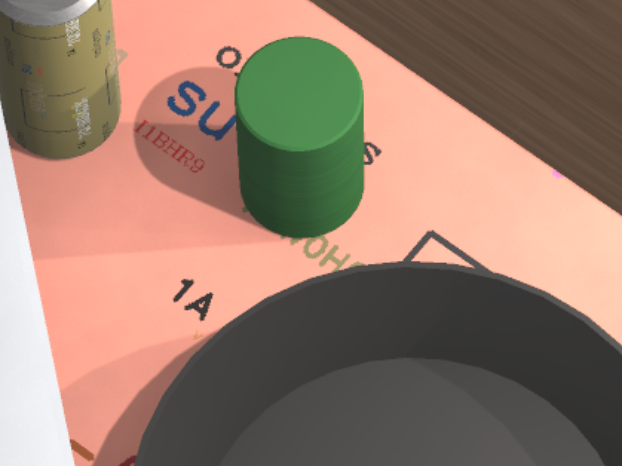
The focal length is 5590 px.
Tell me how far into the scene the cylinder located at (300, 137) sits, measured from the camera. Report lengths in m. 2.37 meters
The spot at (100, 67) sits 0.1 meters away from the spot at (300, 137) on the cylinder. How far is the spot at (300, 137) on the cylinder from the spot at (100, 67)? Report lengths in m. 0.1 meters
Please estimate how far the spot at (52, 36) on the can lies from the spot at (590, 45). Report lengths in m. 0.76 meters
